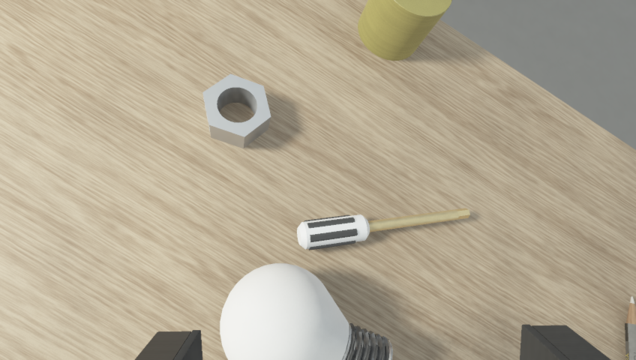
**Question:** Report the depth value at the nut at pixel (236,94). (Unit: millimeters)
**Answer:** ~234 mm

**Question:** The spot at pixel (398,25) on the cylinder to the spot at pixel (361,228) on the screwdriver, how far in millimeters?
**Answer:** ~146 mm

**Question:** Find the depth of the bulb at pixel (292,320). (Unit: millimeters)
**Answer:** ~157 mm

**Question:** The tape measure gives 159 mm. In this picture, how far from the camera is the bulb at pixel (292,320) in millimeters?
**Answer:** 159 mm

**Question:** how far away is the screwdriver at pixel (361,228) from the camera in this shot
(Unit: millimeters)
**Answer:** ~223 mm

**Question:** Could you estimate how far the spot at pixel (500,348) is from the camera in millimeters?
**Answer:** ~241 mm

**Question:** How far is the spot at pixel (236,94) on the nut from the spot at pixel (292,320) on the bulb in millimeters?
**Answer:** ~150 mm

